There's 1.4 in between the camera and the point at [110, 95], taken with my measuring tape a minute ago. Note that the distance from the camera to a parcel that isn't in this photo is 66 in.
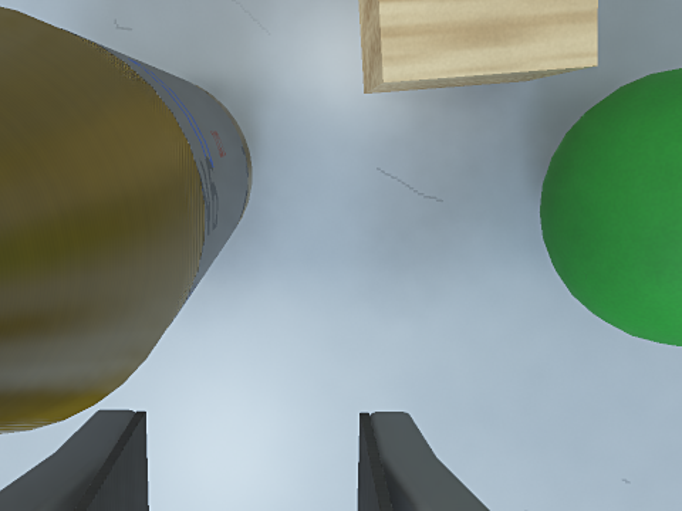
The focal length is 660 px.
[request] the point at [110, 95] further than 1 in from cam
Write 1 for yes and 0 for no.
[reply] 1
